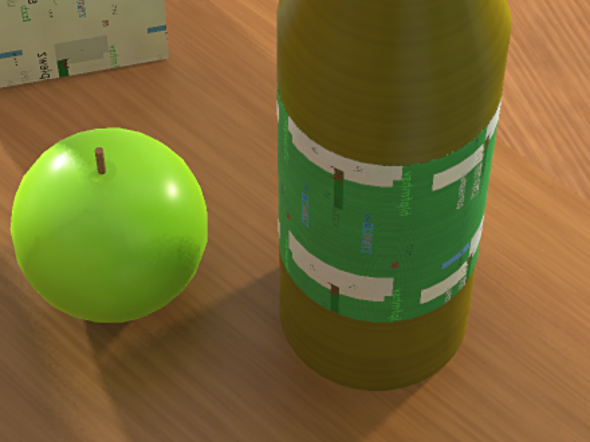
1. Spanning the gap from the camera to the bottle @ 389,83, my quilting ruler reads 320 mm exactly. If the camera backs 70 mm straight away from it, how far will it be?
390 mm
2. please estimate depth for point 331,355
Roughly 399 mm
